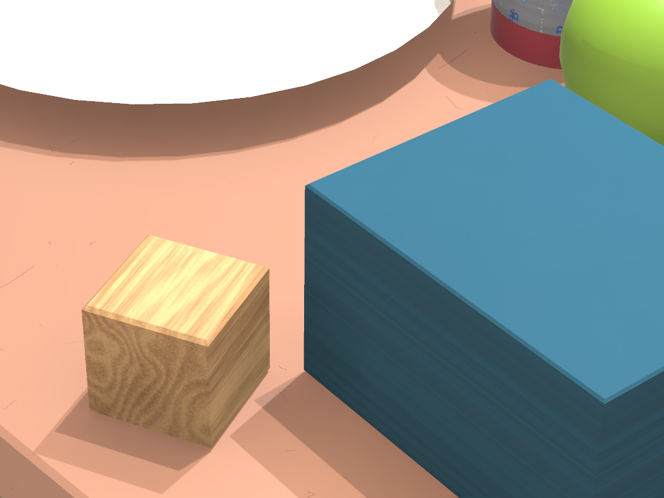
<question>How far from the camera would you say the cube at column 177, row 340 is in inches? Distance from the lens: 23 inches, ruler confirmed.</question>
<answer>According to the information above, 23 inches.</answer>
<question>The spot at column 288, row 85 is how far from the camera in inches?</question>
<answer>The depth is 29 inches.</answer>
